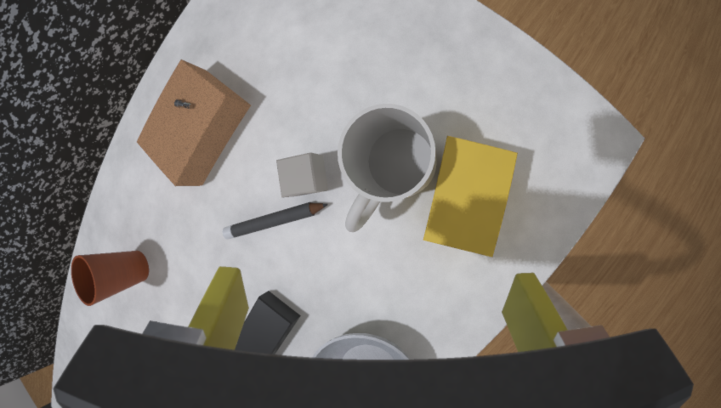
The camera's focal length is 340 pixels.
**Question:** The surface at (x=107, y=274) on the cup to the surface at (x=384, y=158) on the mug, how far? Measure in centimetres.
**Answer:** My estimate is 35.8 cm.

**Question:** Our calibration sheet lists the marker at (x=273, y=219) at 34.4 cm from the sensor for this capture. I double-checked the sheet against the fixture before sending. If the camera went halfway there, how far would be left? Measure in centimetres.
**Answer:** That comes to 17.2 cm.

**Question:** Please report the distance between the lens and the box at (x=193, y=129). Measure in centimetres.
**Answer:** That's 32.3 cm.

